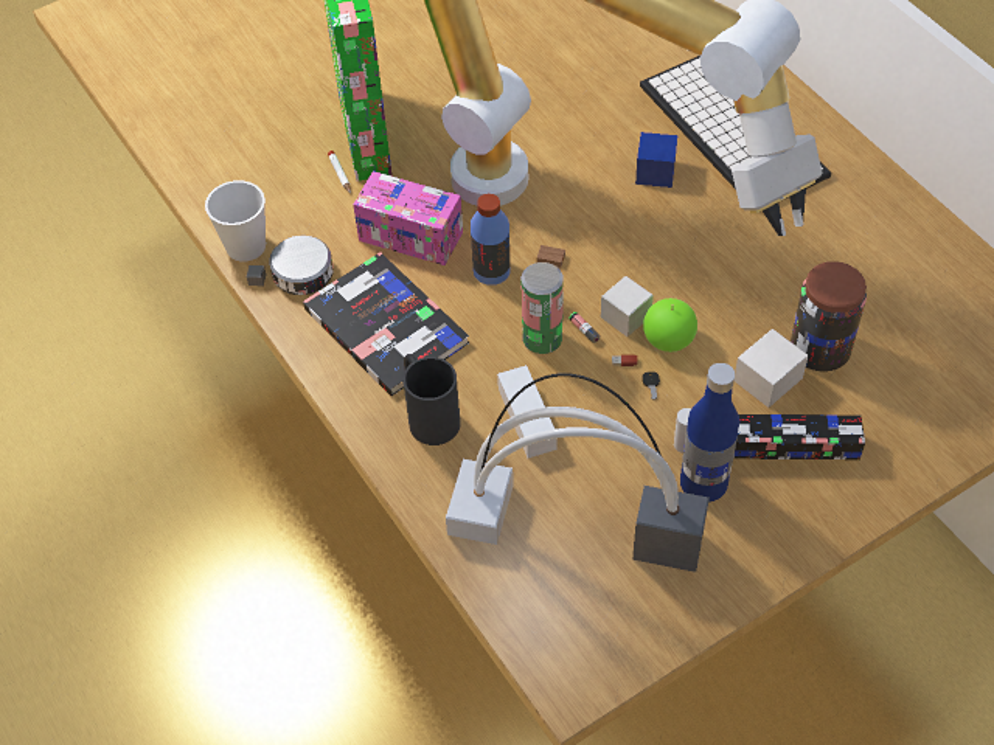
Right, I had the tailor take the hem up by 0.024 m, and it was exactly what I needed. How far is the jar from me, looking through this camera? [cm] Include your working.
Physical size ≈ 7.9 cm
Opposite edges: (797, 309), (859, 323)
Size in pixels = √((859 − 797)² + (323 − 309)²) = 64 px
Focal length ≈ 1490 px
Depth = focal length × physical size / size in pixels = 1490 × 7.9 / 64 = 183.9 cm
